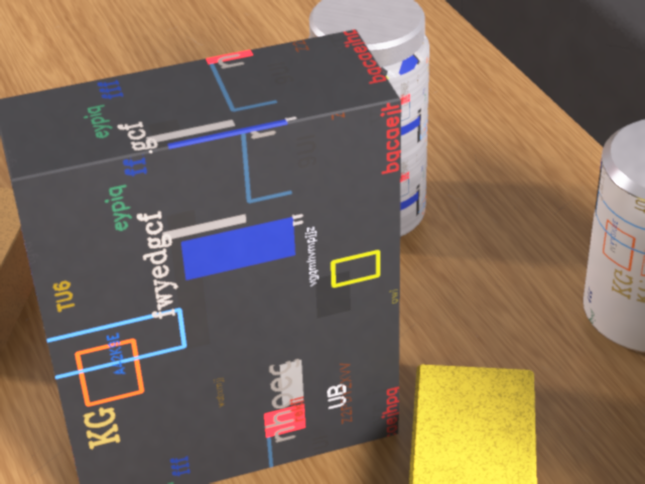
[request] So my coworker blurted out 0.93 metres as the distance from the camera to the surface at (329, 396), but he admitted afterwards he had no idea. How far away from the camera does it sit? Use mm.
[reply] 670mm
